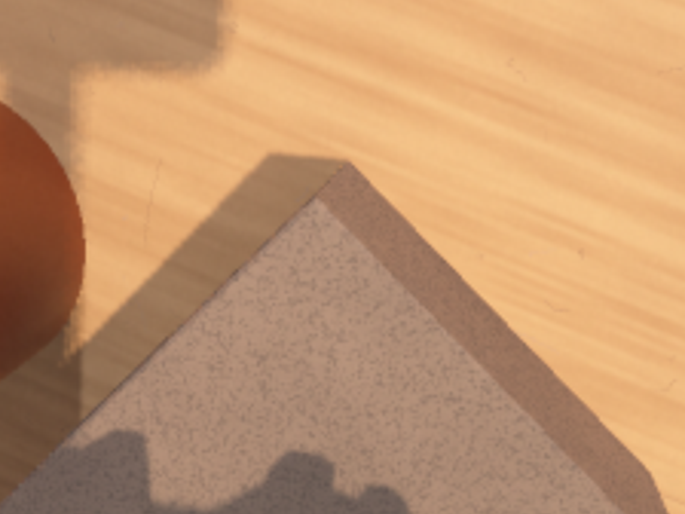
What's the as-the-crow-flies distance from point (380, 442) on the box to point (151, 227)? 8 centimeters
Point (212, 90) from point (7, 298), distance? 6 centimeters
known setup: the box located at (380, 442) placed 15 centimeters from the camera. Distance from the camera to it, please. 15 centimeters
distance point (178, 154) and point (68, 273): 4 centimeters
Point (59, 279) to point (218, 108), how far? 5 centimeters
